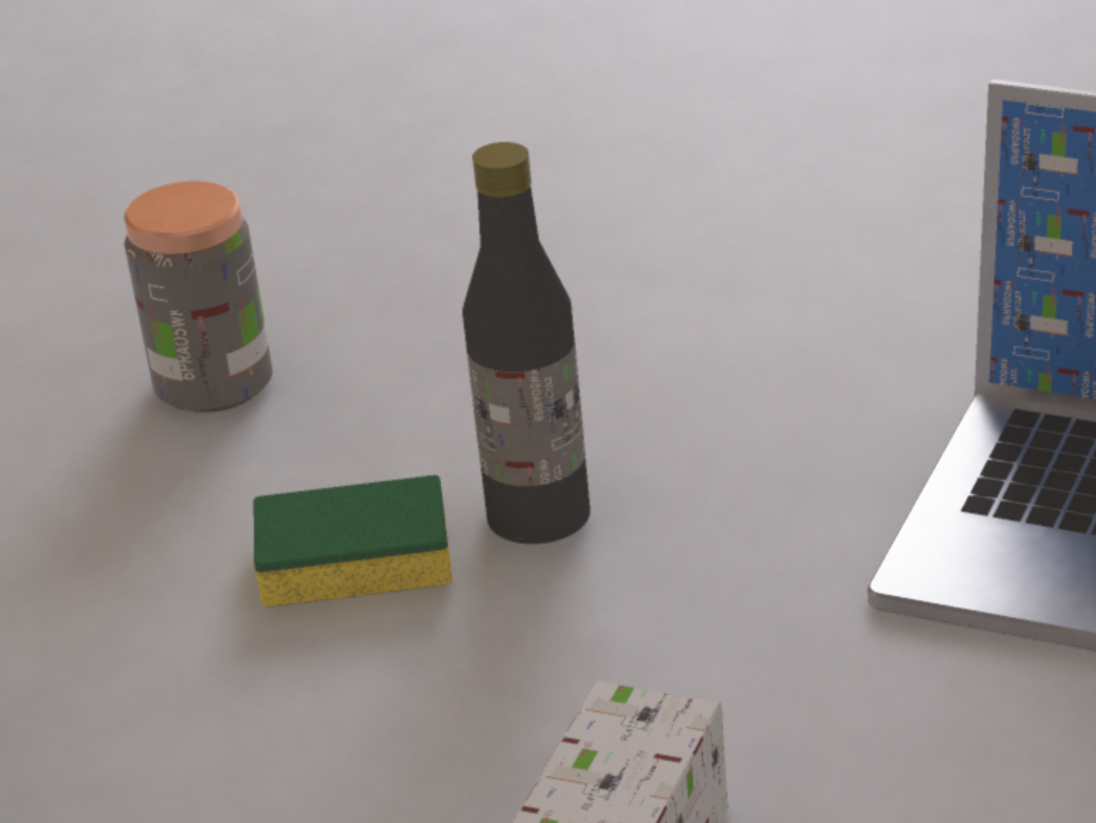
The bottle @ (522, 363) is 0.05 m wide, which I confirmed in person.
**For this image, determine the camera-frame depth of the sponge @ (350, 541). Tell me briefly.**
1.3 m.

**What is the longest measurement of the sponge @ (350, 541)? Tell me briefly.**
It's 0.09 m long.

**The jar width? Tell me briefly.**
0.06 m

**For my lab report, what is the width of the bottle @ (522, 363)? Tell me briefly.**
0.05 m wide.

